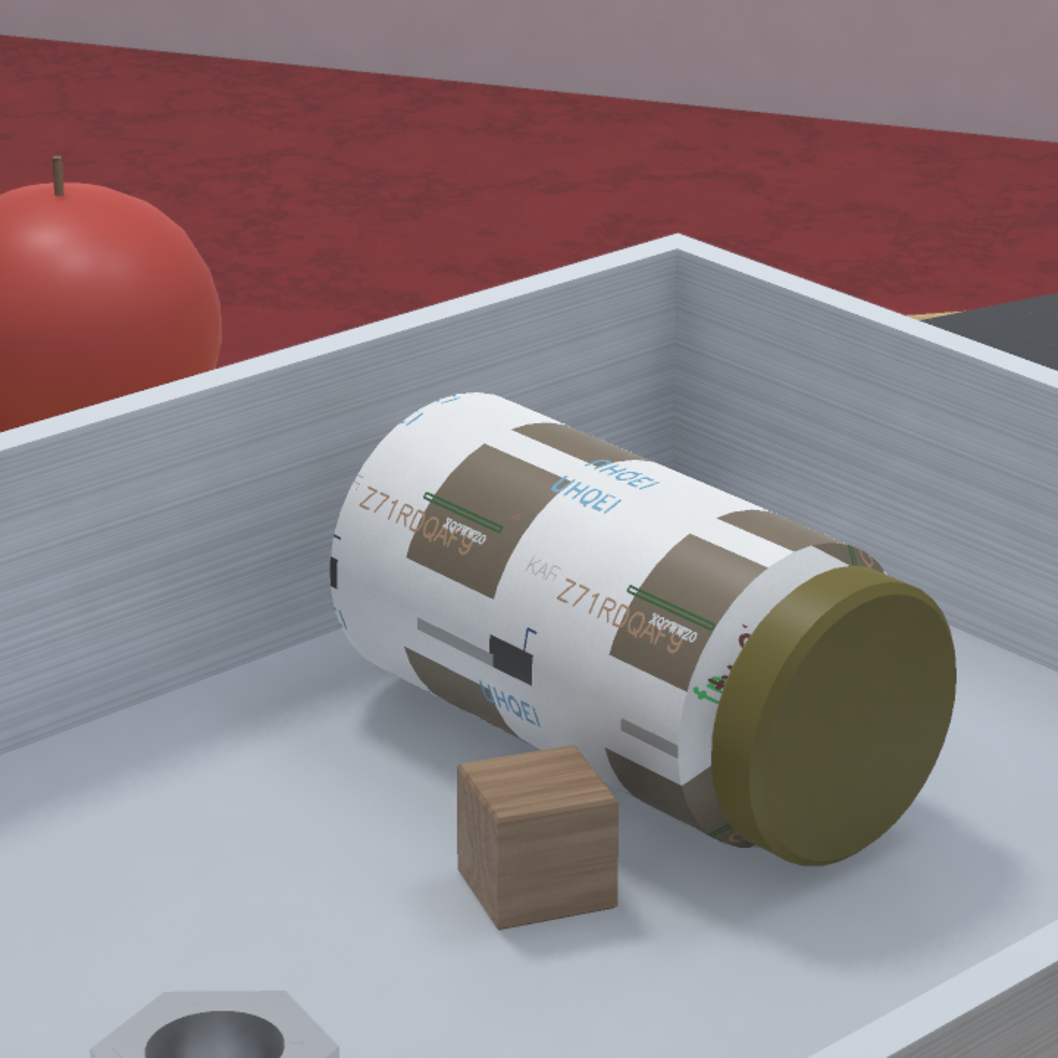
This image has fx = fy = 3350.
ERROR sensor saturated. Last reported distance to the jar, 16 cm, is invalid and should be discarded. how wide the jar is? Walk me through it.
Depth ≈ 72.0 cm
Endpoints: (586, 757), (703, 484)
Size in the image = √((703 − 586)² + (757 − 484)²) = 297 px
Real size = depth × size in the image ÷ focal length = 72.0 × 297 ÷ 3350 = 6.4 cm
